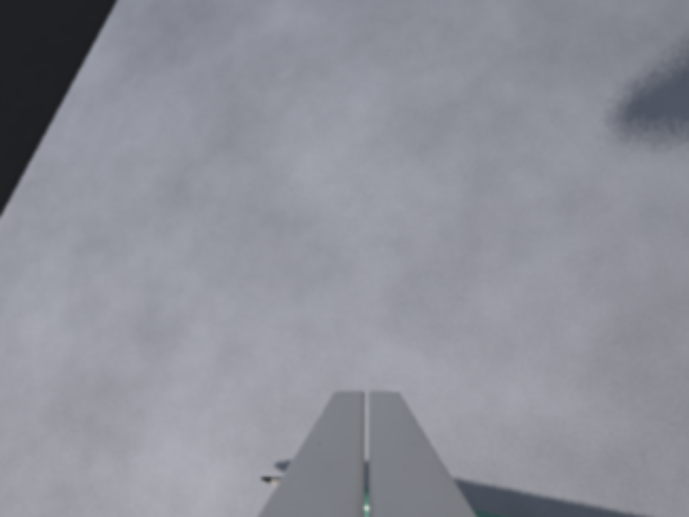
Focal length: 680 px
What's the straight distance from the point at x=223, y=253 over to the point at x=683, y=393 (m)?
0.179m

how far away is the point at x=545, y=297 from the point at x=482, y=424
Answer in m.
0.049m

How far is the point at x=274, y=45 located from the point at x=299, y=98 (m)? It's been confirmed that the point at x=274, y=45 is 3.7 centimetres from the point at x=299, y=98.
0.037m

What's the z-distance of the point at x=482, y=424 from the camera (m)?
0.223m

